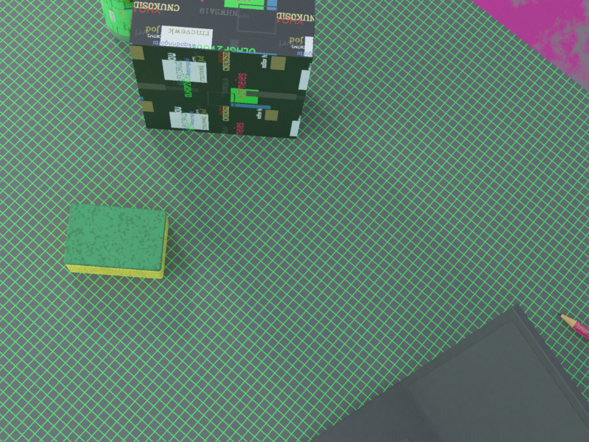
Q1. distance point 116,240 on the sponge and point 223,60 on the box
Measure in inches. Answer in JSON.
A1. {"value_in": 8.5}

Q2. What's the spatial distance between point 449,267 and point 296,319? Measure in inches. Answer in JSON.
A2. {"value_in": 6.5}

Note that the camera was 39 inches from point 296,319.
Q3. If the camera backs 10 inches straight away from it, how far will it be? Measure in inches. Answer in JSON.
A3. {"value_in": 49}

